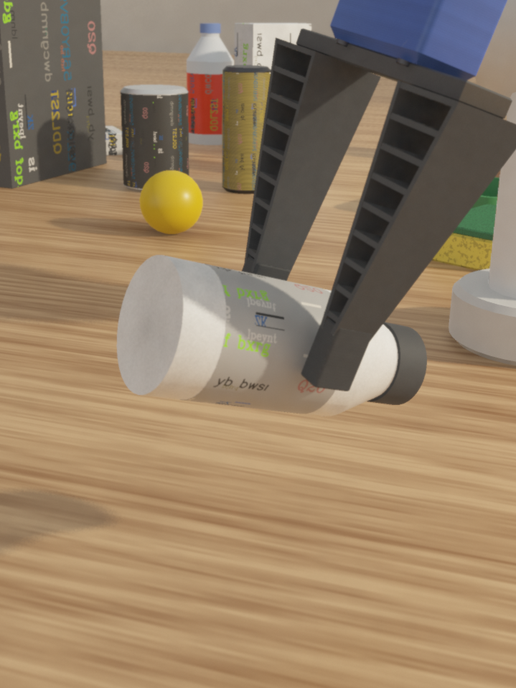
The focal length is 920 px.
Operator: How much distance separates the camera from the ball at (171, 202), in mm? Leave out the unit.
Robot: 803
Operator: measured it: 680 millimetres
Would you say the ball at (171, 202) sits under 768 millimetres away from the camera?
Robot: Yes
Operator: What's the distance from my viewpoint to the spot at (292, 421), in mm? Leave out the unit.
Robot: 395
